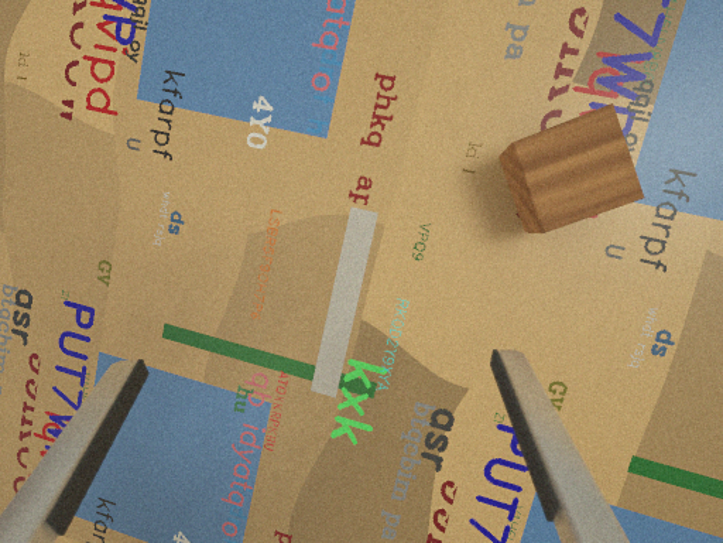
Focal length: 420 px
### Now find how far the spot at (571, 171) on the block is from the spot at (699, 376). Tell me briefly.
Straight line: 0.096 m.

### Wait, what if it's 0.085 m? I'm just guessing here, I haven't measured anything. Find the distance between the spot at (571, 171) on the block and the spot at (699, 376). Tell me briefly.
About 0.096 m apart.

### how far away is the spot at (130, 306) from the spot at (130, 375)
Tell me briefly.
Around 0.114 m, point to point.

